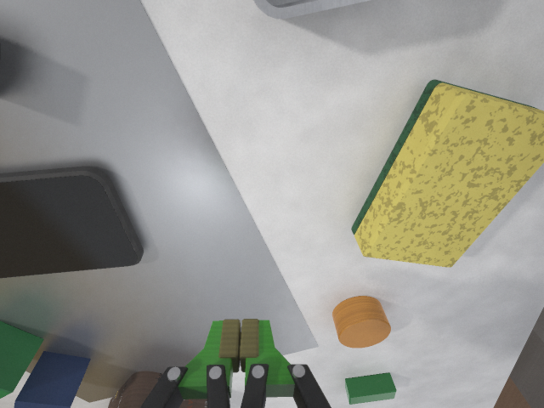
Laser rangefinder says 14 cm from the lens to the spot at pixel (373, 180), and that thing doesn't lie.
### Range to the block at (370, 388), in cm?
~26.1 cm

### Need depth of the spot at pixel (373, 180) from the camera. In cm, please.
14 cm

